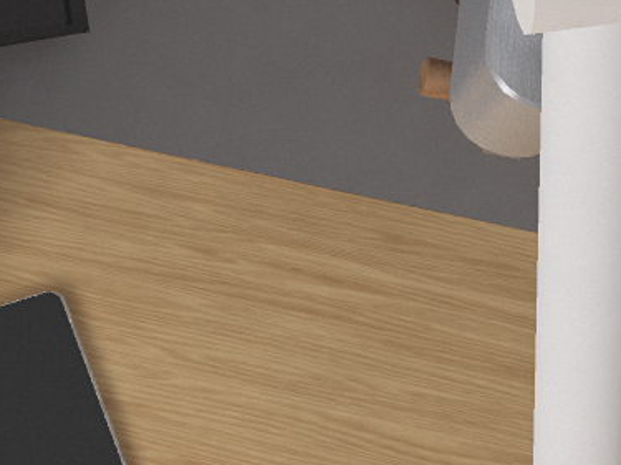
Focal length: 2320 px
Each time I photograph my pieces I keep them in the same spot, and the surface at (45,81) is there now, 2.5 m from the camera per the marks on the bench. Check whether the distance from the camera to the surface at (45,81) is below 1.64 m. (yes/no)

No

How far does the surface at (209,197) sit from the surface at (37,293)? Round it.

0.12 m

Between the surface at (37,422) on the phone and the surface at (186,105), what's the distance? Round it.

1.26 m

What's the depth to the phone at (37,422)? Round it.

1.24 m

